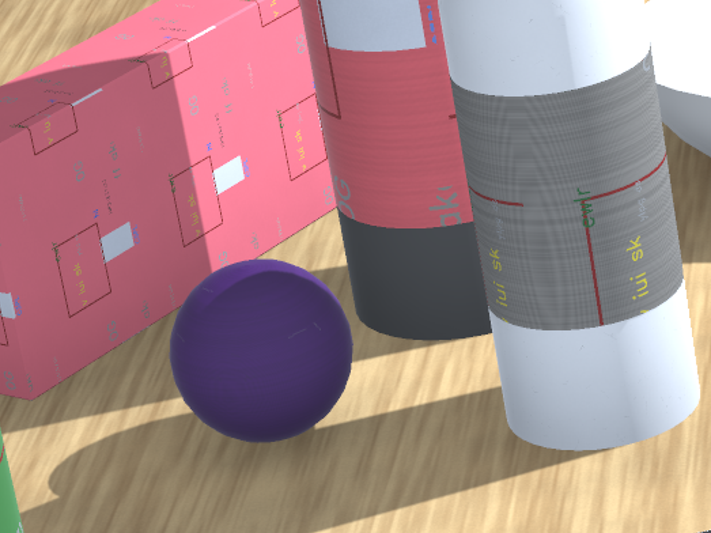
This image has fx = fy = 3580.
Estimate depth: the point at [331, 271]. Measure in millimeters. approx. 1232 mm
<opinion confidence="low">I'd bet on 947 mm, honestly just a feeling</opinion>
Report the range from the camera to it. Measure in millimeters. approx. 1232 mm
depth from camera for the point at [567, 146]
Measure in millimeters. approx. 1035 mm
